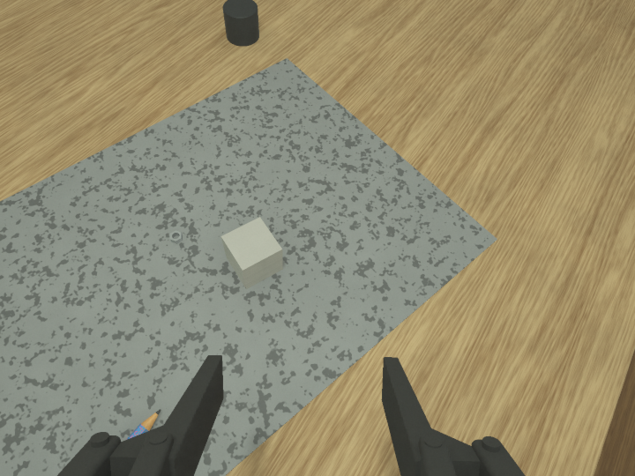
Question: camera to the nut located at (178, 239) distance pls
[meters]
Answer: 0.391 m

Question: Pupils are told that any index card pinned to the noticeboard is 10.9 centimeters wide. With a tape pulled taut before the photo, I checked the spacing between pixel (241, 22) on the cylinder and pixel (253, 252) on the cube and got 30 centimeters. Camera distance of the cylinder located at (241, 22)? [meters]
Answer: 0.515 m

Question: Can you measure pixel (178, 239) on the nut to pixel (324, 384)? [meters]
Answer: 0.175 m

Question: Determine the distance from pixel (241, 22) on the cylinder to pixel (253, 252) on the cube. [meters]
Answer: 0.3 m

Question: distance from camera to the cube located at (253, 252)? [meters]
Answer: 0.36 m

